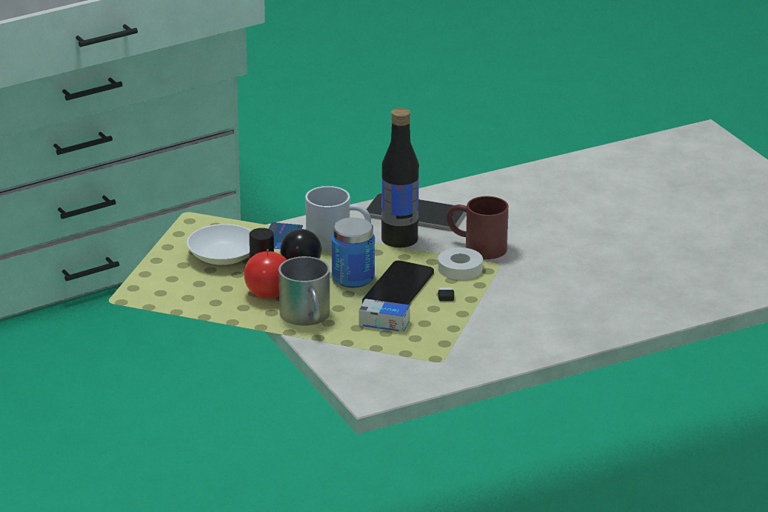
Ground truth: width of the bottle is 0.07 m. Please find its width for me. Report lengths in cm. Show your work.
Real size ≈ 7.0 cm (from the question)
So the width is 7.0 cm.
